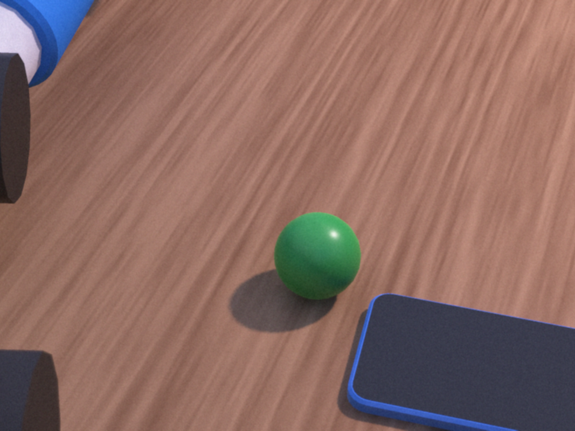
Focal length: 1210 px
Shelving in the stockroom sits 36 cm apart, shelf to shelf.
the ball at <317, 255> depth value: 57 cm
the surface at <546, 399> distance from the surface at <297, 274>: 13 cm
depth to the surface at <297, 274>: 58 cm
